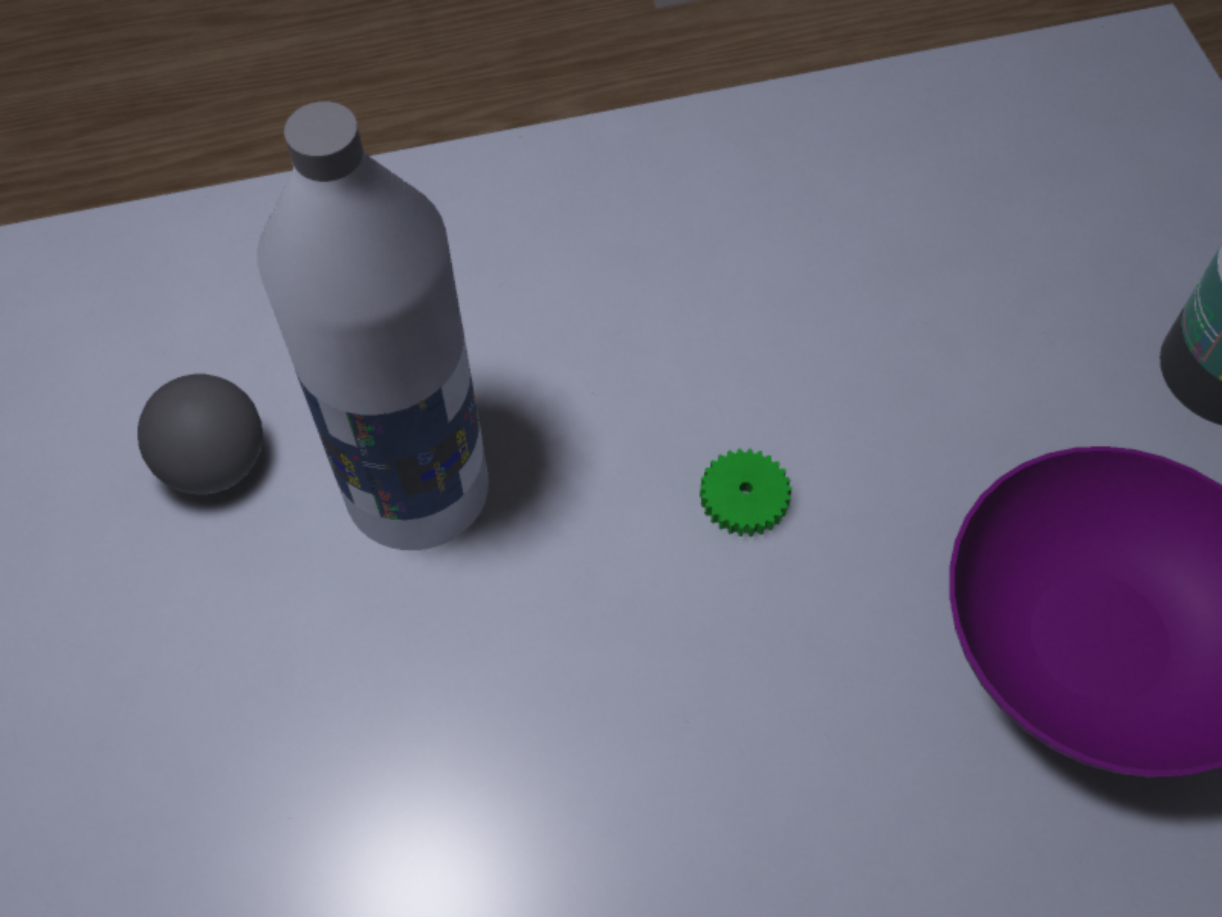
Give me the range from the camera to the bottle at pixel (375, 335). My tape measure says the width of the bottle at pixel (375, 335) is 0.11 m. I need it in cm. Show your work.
True size: about 11.0 cm (given)
Opposite edges: (291, 355), (456, 294)
Size in the image = sqrt((456 - 291)^2 + (355 - 294)^2) = 176 px
Focal length: about 1390 px
Distance from the camera = focal length * true size / size in the image = 1390 * 11.0 / 176 = 86.9 cm
